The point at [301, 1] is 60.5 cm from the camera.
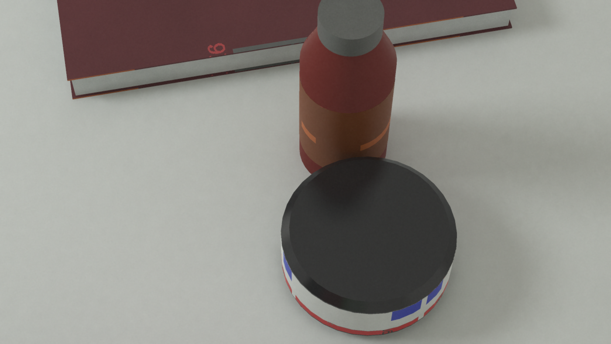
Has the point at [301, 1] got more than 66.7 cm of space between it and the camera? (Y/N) N
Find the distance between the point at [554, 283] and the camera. 54.9 cm
